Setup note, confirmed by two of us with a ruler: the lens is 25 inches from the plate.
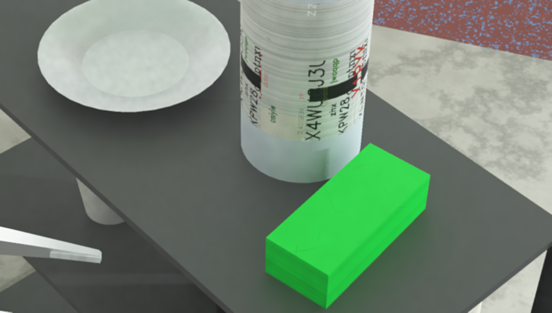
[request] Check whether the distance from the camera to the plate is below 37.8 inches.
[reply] yes
